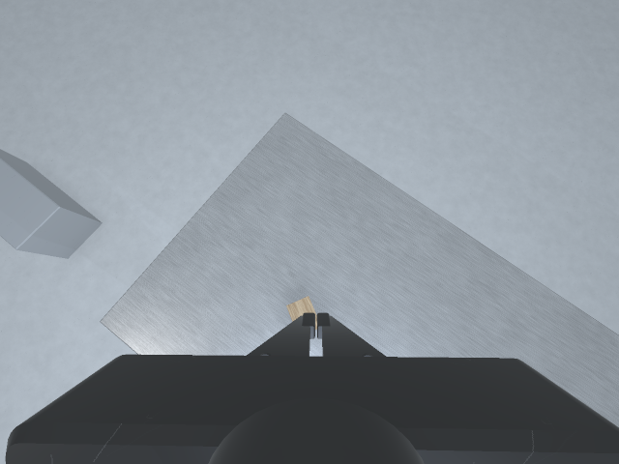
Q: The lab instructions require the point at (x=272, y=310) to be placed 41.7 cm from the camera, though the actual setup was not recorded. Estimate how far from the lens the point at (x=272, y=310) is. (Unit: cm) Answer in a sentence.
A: Relative to the camera, the point at (x=272, y=310) sits at a depth of 46.5 cm.
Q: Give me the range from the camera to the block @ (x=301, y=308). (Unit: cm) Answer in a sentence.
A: The camera is separated from the block @ (x=301, y=308) by 41.1 cm.
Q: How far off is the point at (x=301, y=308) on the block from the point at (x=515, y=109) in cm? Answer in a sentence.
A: The 3D distance between the point at (x=301, y=308) on the block and the point at (x=515, y=109) comes to 196.5 cm.
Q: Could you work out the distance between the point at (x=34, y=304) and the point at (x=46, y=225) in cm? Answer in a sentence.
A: The distance from the point at (x=34, y=304) to the point at (x=46, y=225) is 44.8 cm.
